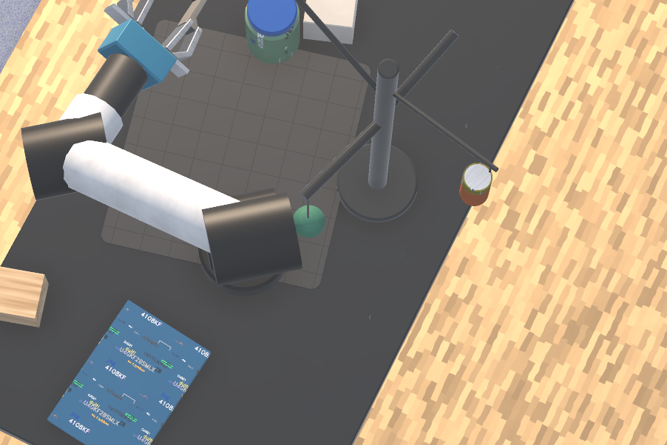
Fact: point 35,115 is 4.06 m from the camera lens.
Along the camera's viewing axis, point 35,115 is 4.06 m out.
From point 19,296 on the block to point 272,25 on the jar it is 0.46 m.
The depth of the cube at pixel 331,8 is 3.13 m.
